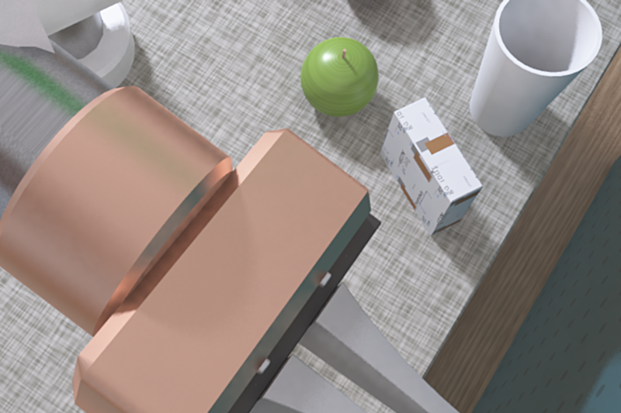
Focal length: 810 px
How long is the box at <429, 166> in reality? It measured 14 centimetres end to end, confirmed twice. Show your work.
Physical size ≈ 14.0 cm (given)
There's nothing to calculate: the length is 14.0 cm.
